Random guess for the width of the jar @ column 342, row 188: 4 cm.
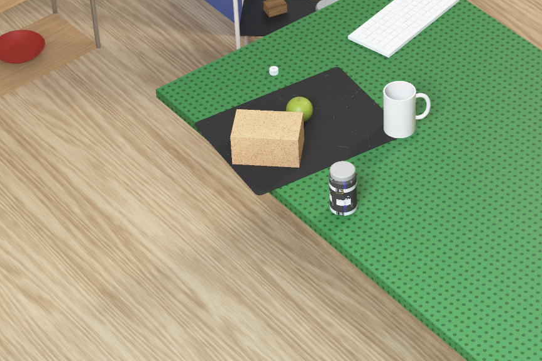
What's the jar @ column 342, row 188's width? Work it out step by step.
Distance from the camera ≈ 426.5 cm
Opposite edges: (329, 189), (356, 188)
Apparent size = √((356 − 329)² + (189 − 188)²) = 27 px
Focal length ≈ 1900 px
Physical size = distance from the camera × apparent size / focal length = 426.5 × 27 / 1900 = 6.1 cm
